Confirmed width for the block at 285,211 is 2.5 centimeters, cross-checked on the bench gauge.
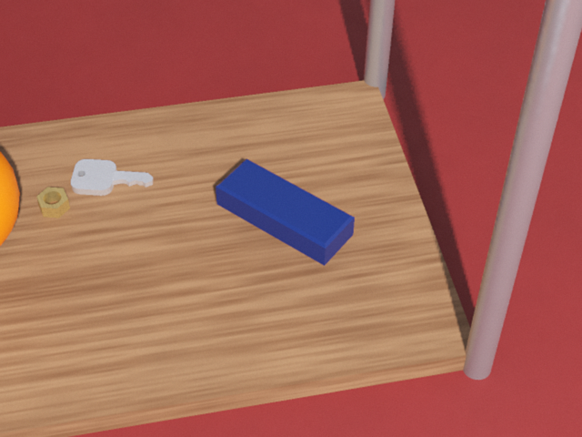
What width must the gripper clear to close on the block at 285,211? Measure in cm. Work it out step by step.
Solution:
True size = 2.5 cm (as stated)
Answer: 2.5 cm
